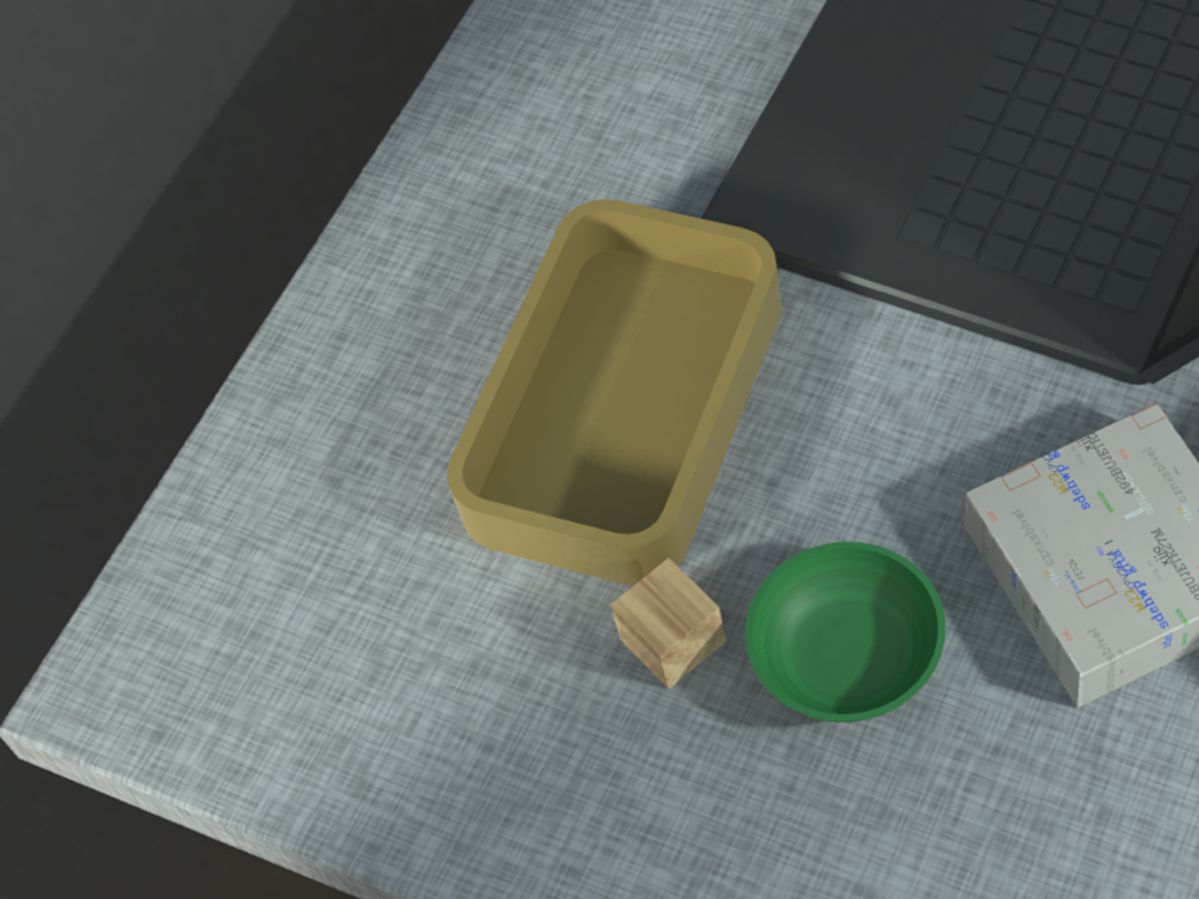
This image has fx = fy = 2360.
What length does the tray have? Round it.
~7 inches
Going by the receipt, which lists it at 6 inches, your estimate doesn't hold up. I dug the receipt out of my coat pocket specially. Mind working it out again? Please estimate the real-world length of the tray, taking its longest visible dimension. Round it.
6 inches
